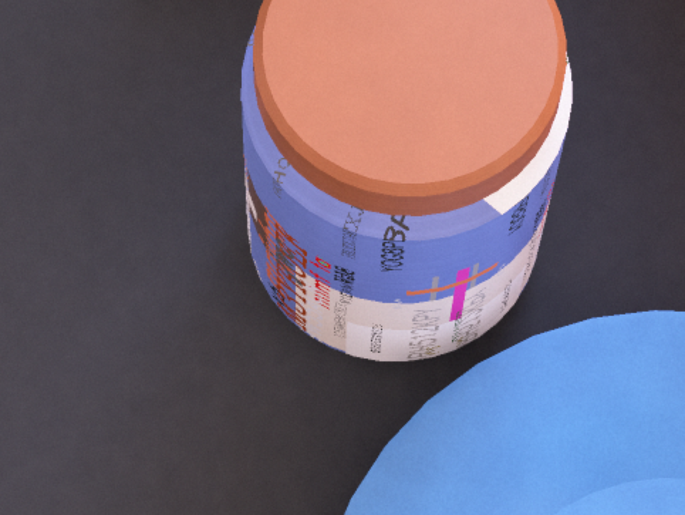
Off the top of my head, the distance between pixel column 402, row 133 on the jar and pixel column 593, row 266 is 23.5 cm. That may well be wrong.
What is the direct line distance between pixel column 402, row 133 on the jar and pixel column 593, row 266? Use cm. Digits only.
11.9
